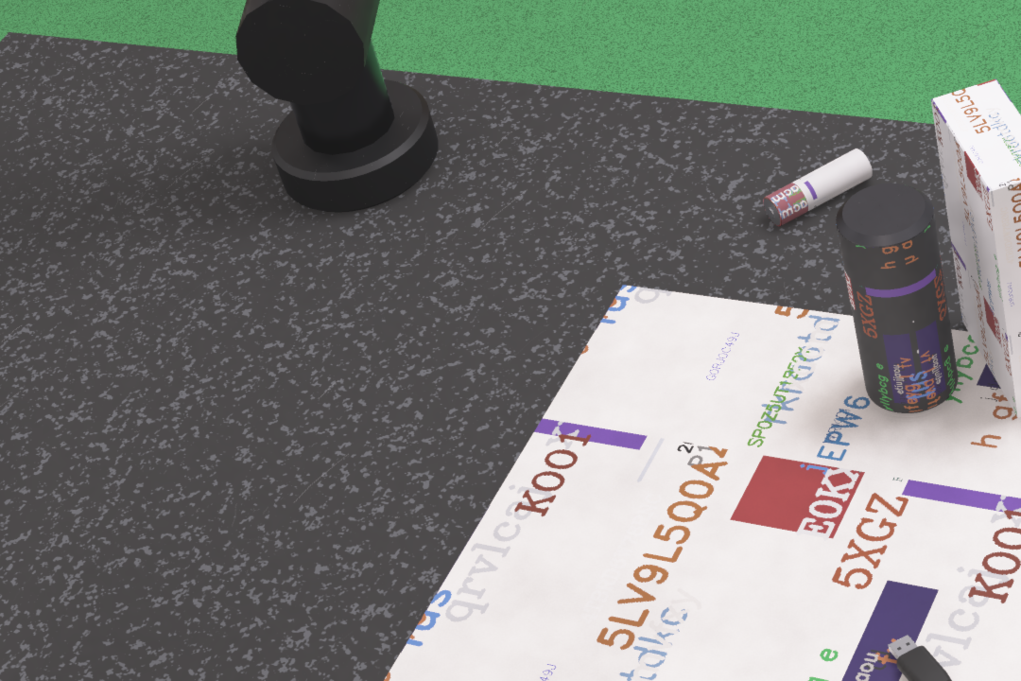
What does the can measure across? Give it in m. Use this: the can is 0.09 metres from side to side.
From what you told me, 0.09 metres.
